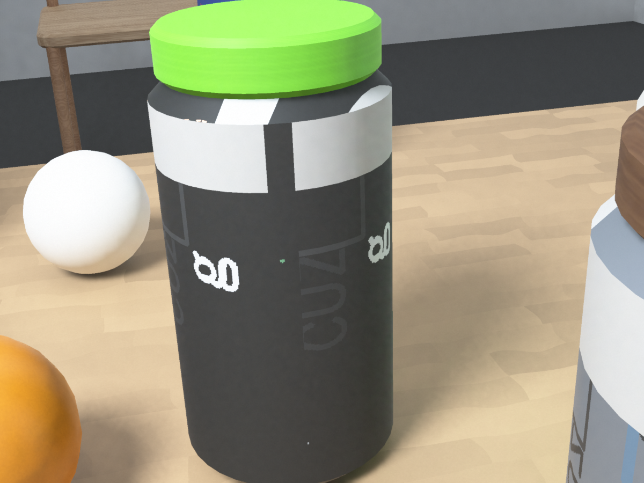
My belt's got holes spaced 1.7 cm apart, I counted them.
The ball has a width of 5.5 cm.
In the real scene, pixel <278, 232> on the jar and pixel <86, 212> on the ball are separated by 17.5 cm, point to point.
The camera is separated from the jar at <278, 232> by 22.3 cm.
